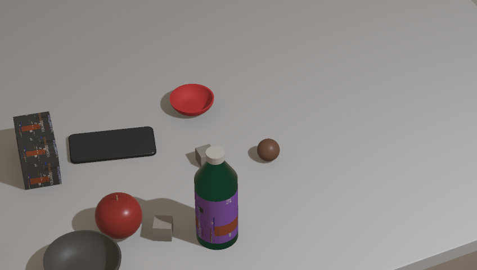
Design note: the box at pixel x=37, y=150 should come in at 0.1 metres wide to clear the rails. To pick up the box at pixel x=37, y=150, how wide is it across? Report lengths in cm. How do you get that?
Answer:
Depth ≈ 235.6 cm
Edges: (18, 153), (56, 147)
Span in pixels = sqrt((56 - 18)^2 + (153 - 147)^2) = 38 px
Focal length ≈ 1400 px
Actual span = depth * span in pixels / focal length = 235.6 * 38 / 1400 = 6.4 cm
